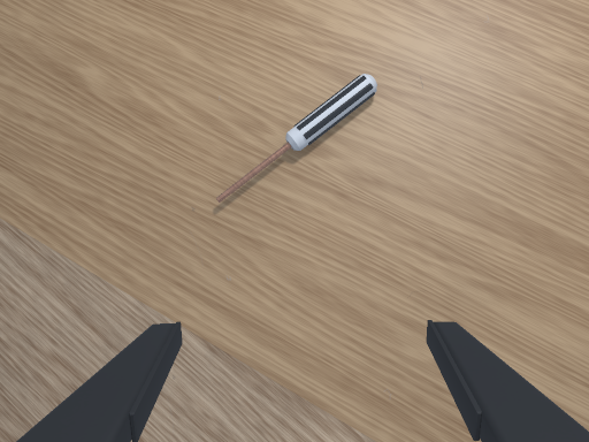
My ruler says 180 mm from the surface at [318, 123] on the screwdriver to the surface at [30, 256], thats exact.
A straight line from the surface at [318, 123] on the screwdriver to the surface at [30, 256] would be 180 mm long.
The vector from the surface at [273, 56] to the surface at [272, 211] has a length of 94 mm.
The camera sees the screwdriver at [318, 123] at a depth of 279 mm.
